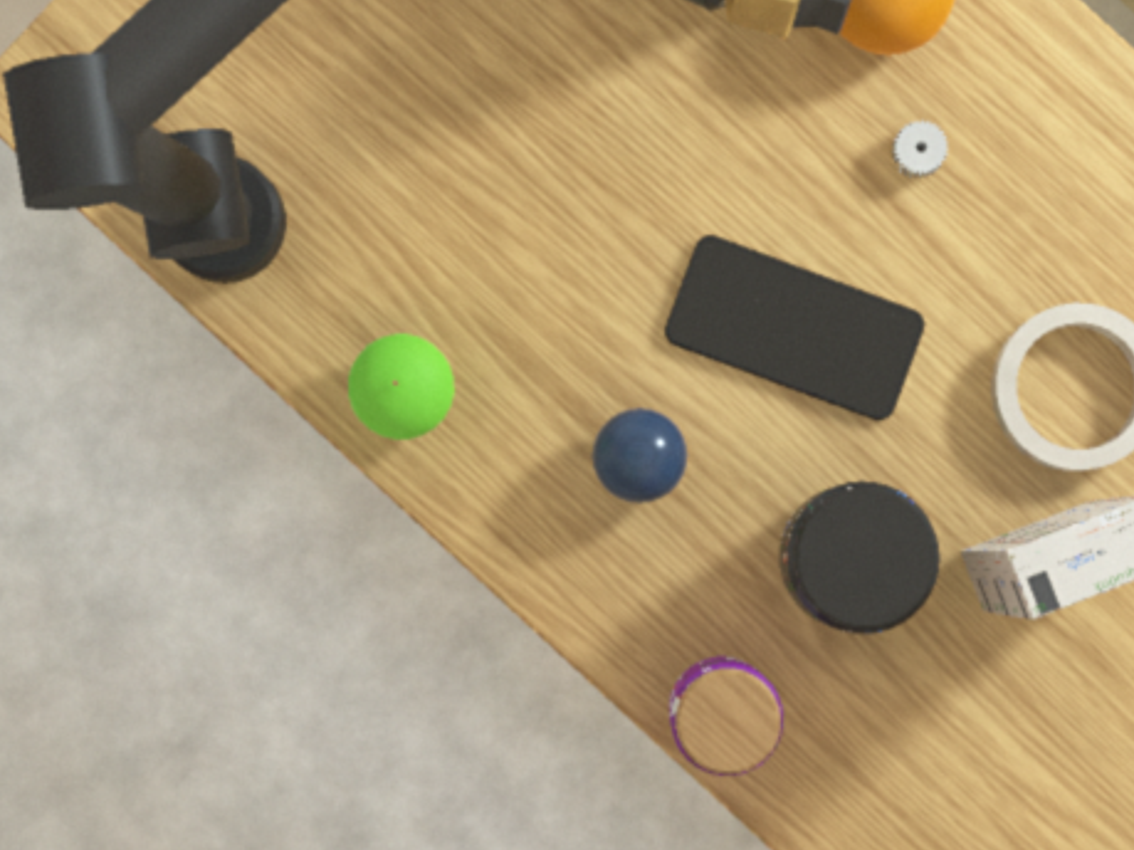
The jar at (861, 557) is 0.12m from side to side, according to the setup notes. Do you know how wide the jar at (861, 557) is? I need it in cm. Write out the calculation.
Actual span ≈ 12.0 cm (as stated)
So the width is 12.0 cm.
